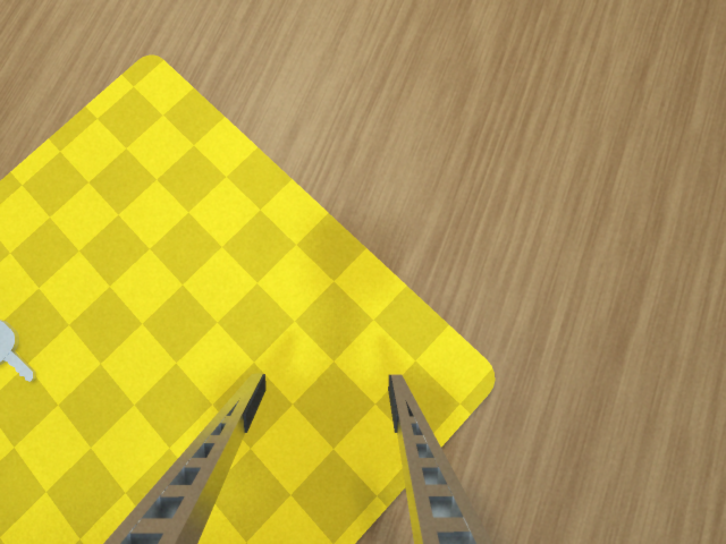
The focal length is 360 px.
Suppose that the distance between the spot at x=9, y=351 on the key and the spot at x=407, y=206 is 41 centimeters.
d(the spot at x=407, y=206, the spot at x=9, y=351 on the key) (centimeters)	41
